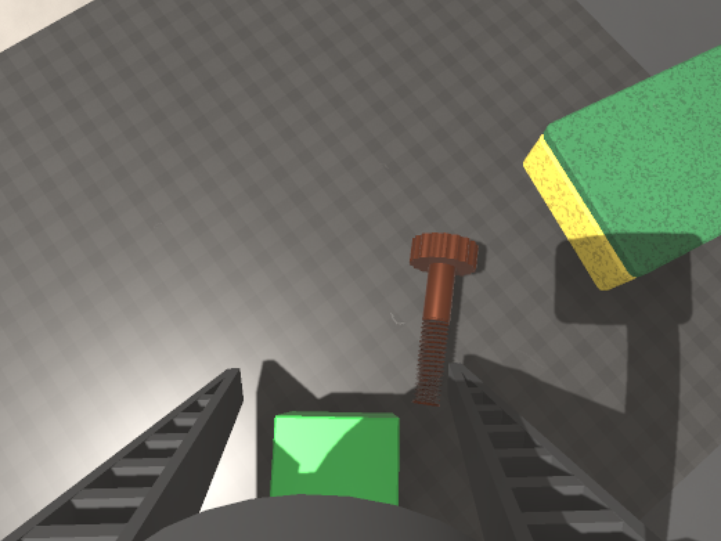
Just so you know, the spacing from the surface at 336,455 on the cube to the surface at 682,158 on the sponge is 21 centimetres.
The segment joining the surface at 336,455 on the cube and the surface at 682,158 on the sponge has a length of 21 centimetres.
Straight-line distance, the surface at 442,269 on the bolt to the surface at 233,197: 12.1 centimetres.
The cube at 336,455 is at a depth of 18.9 centimetres.
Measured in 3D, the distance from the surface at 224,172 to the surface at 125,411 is 13.4 centimetres.
